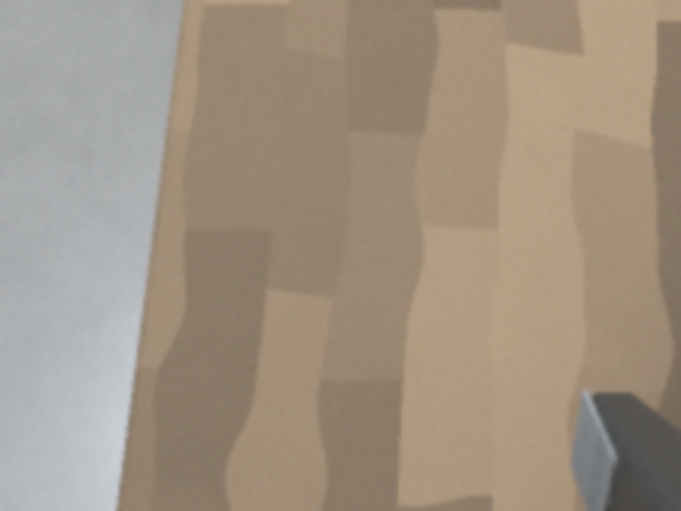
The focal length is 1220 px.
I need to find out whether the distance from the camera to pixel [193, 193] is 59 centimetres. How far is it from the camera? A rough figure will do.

33 centimetres.

